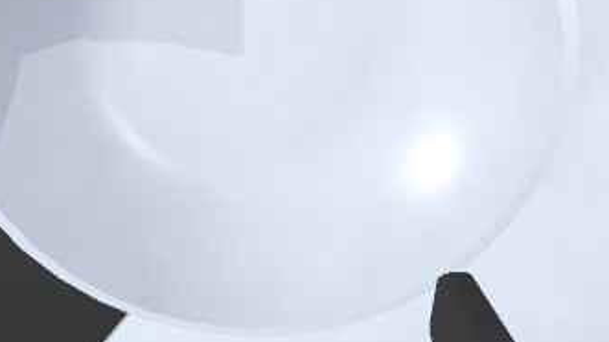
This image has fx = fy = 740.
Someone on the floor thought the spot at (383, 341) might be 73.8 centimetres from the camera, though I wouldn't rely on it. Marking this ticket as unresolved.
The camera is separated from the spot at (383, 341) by 23.5 centimetres.
